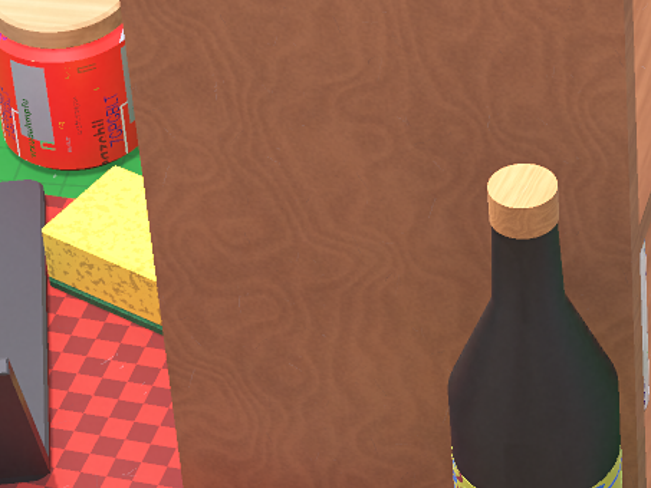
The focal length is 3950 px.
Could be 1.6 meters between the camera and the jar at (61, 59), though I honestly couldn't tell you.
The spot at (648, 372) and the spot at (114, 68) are 0.4 meters apart.
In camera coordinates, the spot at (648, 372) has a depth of 2 meters.
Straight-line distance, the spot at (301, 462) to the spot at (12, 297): 0.2 meters.
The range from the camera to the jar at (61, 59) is 2.1 meters.
